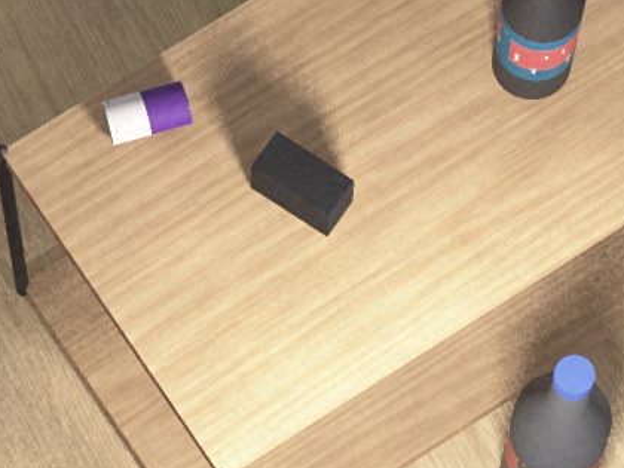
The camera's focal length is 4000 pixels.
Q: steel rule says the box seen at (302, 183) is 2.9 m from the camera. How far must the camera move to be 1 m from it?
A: 1.9 m.
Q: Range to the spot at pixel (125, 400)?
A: Roughly 3.22 m.
